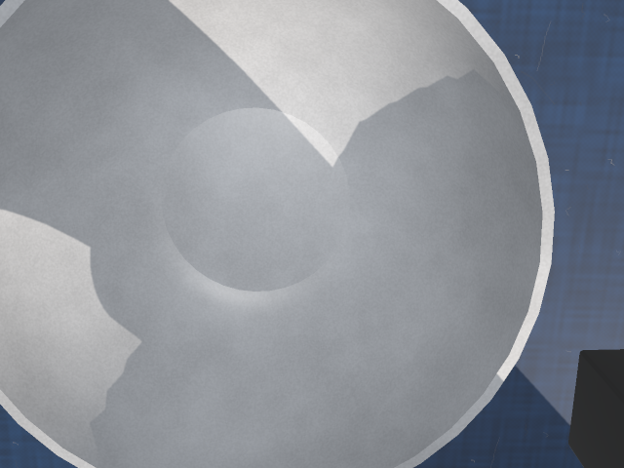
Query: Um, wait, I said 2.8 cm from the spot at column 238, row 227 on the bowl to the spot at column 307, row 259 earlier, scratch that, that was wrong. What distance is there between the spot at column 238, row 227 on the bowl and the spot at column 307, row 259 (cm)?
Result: Close to 2.6 cm.
